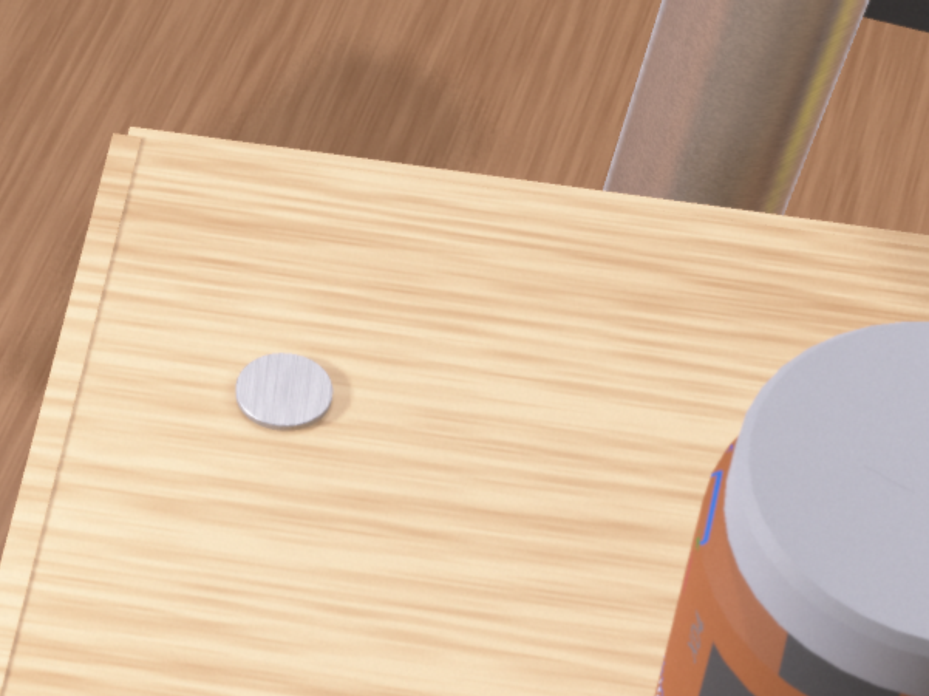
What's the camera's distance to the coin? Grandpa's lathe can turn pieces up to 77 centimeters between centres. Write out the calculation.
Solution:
Actual span ~ 2.1 cm
Edges: (235, 392), (331, 392)
Span in pixels = 331 - 235 = 96 px
Focal length ~ 3090 px
Distance from the camera = focal length * actual span / span in pixels = 3090 * 2.1 / 96 = 67.6 cm
